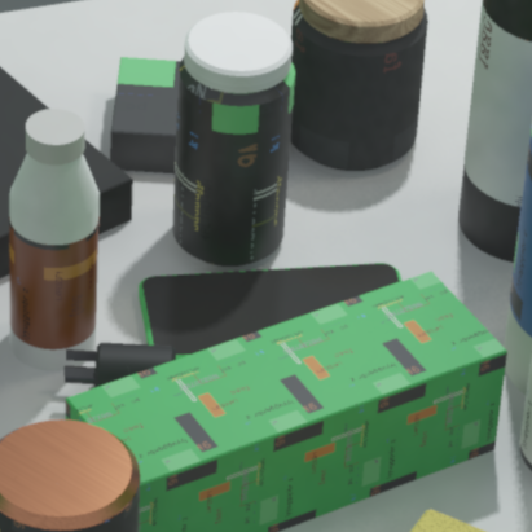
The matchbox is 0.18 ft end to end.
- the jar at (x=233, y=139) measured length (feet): 0.5
